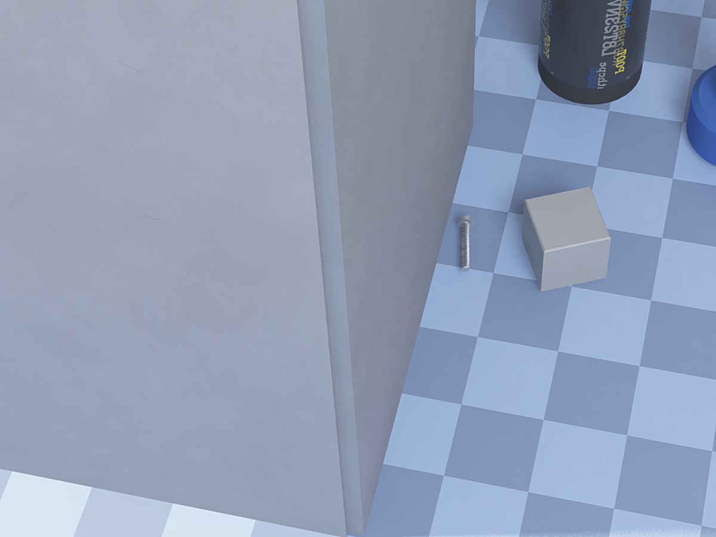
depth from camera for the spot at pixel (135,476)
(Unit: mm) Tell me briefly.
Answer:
918 mm or so.
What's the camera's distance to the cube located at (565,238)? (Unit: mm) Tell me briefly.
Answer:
979 mm, roughly.
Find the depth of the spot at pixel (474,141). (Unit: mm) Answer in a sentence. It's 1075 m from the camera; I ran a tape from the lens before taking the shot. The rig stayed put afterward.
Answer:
Roughly 1075 mm. The 1075 m figure must have the wrong number or unit.
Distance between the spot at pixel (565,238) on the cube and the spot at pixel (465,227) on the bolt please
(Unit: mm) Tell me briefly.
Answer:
About 72 mm.
